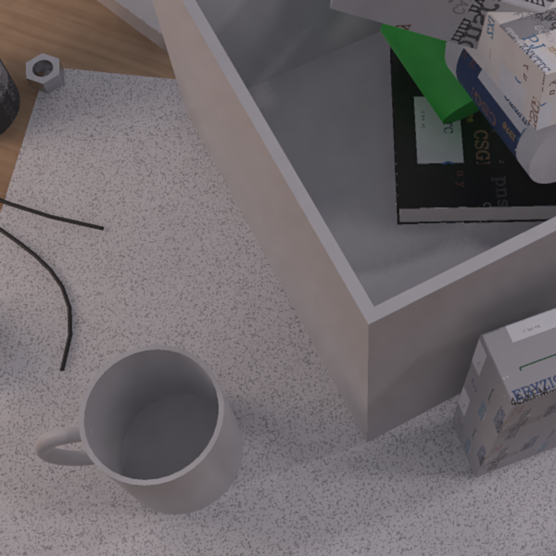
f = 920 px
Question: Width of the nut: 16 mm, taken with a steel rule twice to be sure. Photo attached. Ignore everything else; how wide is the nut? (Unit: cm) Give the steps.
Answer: Actual size = 1.6 cm, as given
No estimate is needed, so the answer is 1.6 cm.
